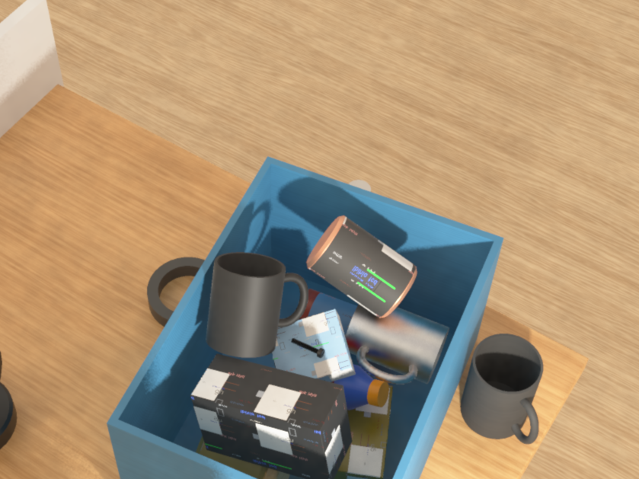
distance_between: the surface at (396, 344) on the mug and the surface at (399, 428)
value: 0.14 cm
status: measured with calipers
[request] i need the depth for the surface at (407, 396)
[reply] 1.47 m
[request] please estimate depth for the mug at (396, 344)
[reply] 1.37 m
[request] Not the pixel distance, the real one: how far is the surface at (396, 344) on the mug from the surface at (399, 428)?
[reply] 0.14 cm can't be right. It looks like about 0.14 m.
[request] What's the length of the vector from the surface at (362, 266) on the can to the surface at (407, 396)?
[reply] 0.23 m
